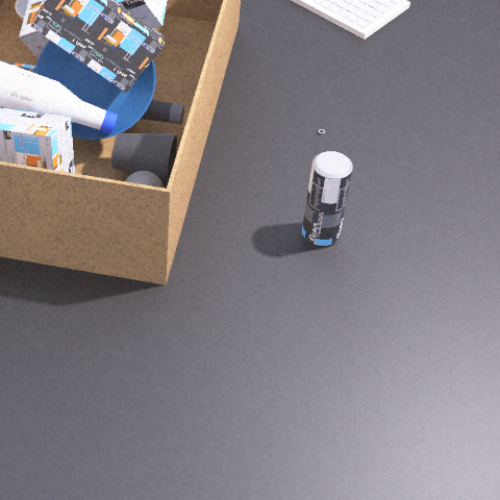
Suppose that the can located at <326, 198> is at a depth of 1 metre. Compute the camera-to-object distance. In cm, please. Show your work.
Depth: about 100.0 cm (your figure)
No estimate is needed, so the answer is 100.0 cm.
